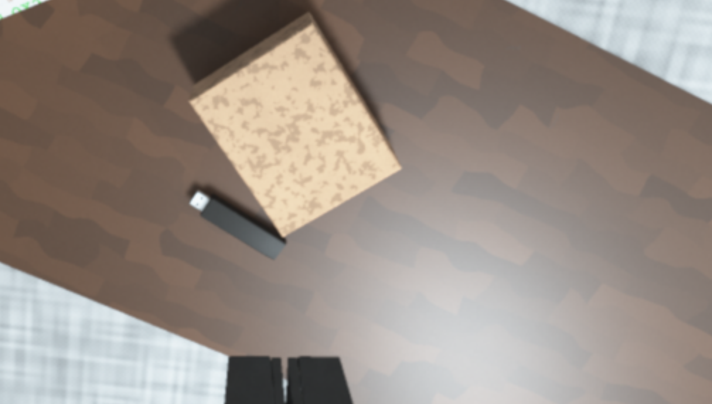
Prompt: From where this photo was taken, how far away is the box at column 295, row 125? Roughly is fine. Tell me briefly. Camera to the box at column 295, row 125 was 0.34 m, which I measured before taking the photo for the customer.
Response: Depth: 0.34 m.

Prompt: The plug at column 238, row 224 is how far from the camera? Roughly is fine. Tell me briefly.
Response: 0.38 m.

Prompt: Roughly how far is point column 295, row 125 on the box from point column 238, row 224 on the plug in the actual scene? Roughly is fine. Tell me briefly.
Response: I get 0.06 m.

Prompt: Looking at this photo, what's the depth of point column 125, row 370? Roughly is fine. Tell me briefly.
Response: That's 0.41 m.

